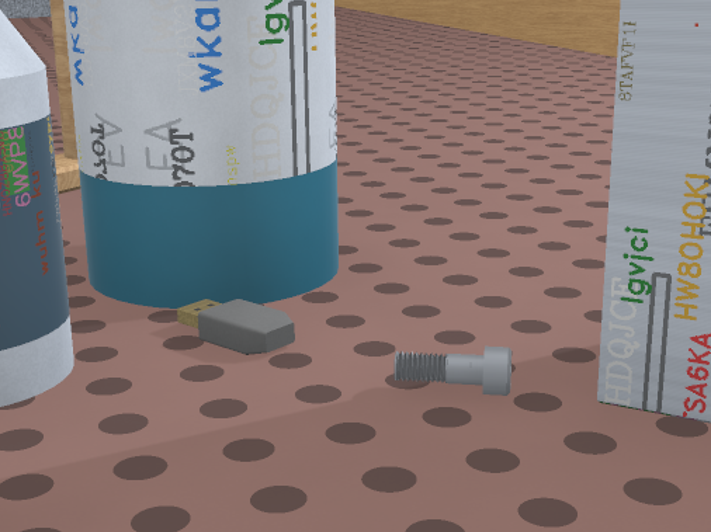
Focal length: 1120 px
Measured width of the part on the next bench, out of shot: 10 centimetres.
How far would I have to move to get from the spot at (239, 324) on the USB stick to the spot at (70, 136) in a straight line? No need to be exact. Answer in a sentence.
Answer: The 3D distance between the spot at (239, 324) on the USB stick and the spot at (70, 136) comes to 25 centimetres.
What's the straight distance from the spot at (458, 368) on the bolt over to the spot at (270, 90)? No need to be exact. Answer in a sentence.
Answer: The segment joining the spot at (458, 368) on the bolt and the spot at (270, 90) has a length of 11 centimetres.
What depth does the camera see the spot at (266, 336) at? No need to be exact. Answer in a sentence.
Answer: In camera coordinates, the spot at (266, 336) has a depth of 31 centimetres.
